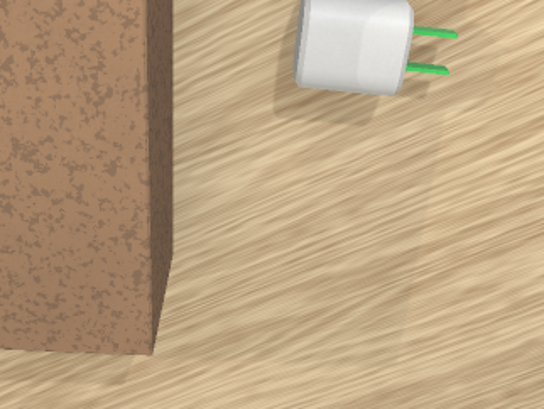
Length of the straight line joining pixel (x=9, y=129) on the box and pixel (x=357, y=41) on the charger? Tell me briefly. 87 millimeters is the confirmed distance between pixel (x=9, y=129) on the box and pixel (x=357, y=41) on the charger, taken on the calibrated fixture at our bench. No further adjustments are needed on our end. It comes to 87 millimeters.
